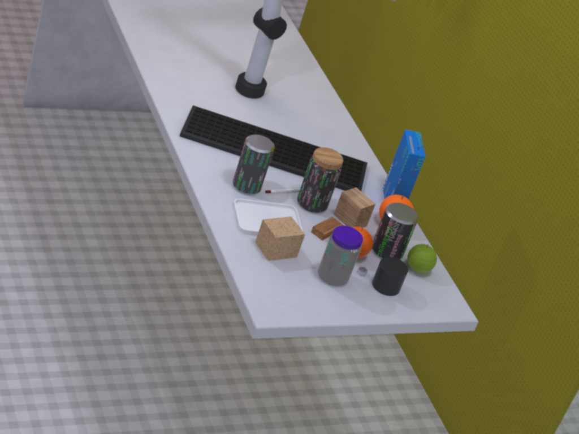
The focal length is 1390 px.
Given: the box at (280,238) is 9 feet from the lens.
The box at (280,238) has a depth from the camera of 9 feet.
